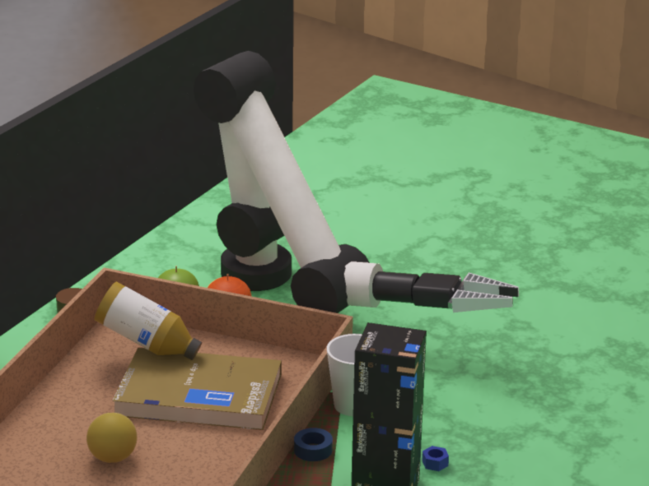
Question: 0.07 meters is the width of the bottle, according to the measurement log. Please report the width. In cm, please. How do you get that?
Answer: Actual size = 7.0 cm (given)
Answer: 7.0 cm
